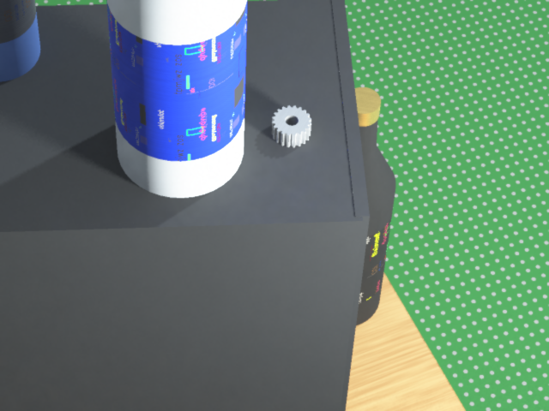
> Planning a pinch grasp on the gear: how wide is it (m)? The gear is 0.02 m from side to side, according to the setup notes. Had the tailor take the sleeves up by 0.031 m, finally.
0.02 m
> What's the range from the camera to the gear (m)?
0.89 m
